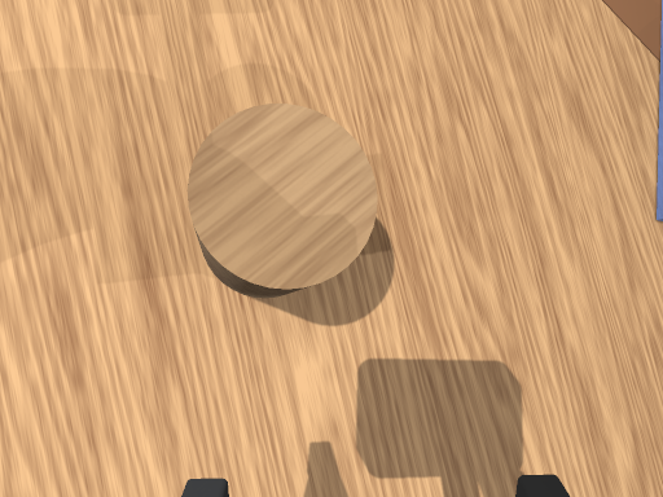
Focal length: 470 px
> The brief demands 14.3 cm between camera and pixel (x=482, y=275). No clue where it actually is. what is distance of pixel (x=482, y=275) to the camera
Along the camera's viewing axis, pixel (x=482, y=275) is 24.5 cm out.
